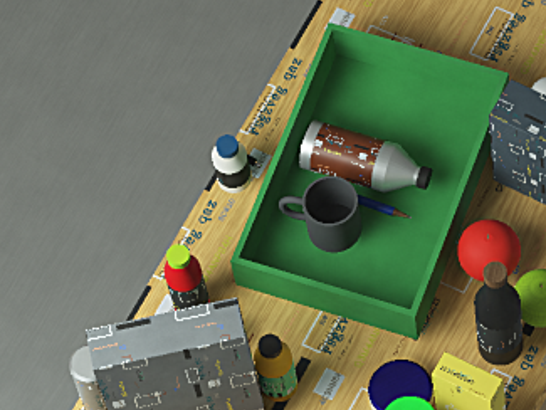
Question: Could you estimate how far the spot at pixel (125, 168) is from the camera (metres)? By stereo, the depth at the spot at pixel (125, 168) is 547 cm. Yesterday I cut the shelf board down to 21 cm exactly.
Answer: Based on your figure, 5.47 metres.

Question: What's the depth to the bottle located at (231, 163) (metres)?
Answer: It's 4.37 metres away.

